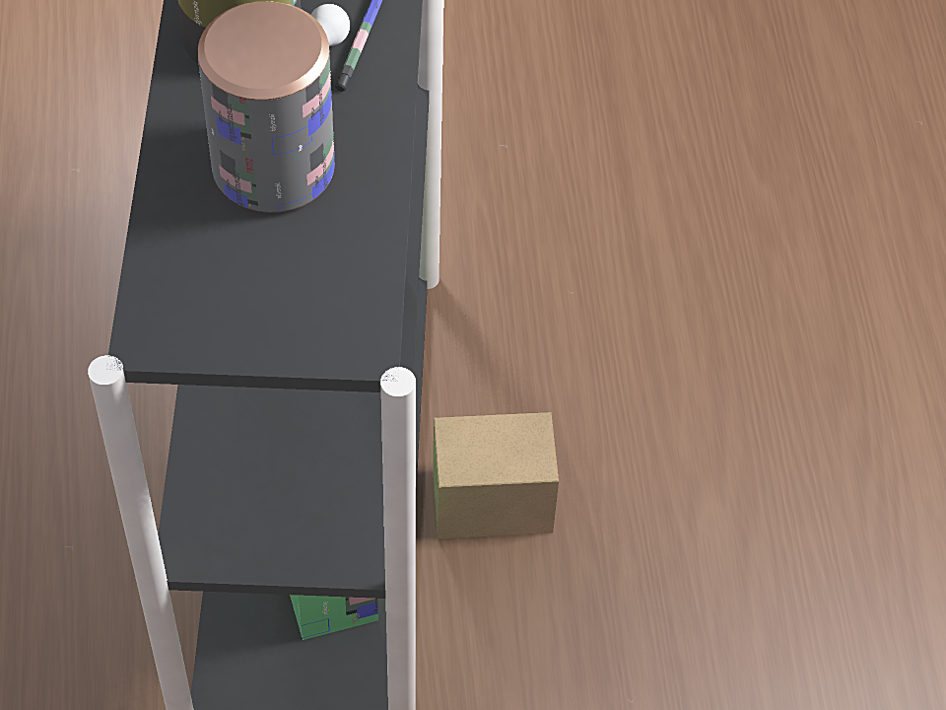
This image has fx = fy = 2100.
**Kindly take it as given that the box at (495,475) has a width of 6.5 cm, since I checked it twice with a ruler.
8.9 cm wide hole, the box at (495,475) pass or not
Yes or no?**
Yes

